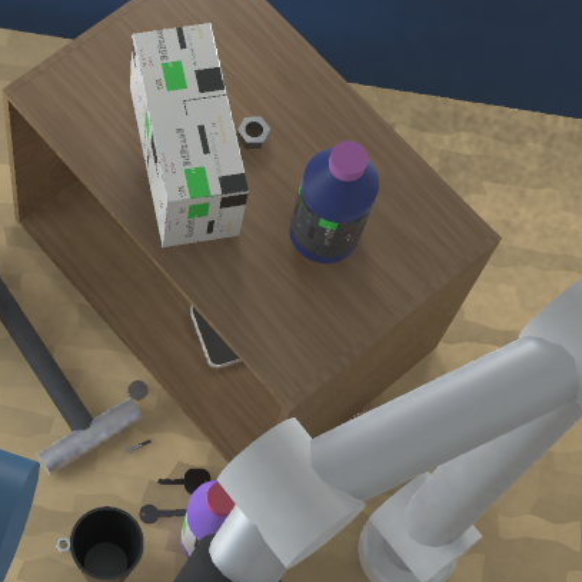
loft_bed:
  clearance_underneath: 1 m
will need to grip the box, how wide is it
around 0.08 m
